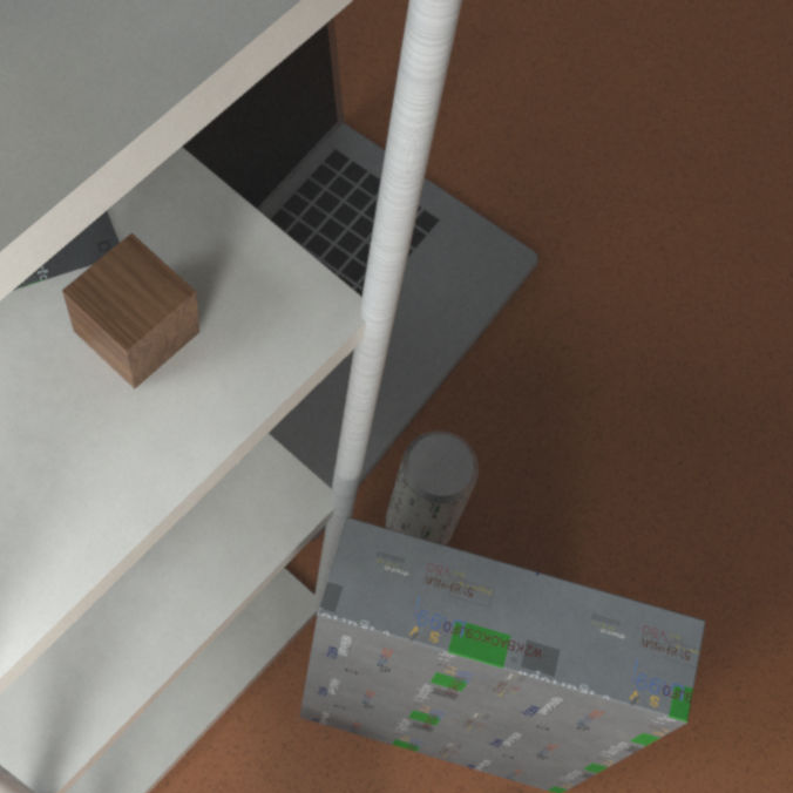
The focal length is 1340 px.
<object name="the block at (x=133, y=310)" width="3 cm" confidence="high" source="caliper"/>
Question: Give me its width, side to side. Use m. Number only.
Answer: 0.03

